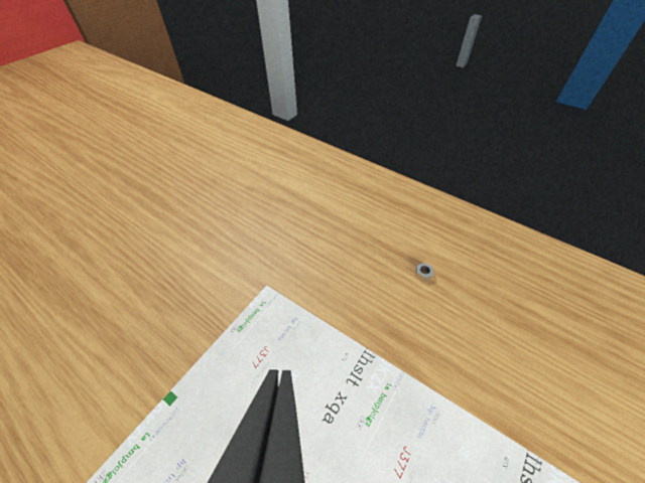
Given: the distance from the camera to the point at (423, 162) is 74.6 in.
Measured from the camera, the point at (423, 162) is 74.6 in away.
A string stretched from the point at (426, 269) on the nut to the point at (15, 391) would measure 19.1 in.
